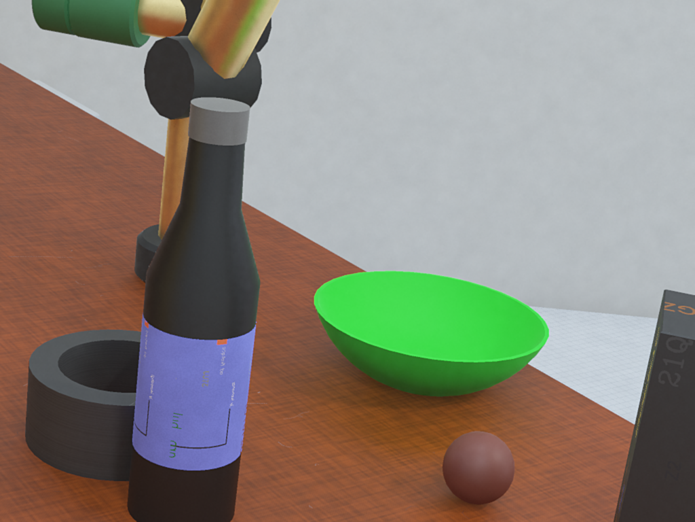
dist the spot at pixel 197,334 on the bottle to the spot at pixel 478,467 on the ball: 19 centimeters
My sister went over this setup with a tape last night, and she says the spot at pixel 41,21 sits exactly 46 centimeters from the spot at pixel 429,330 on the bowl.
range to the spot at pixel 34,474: 74 centimeters
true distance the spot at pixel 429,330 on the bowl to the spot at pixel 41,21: 46 centimeters
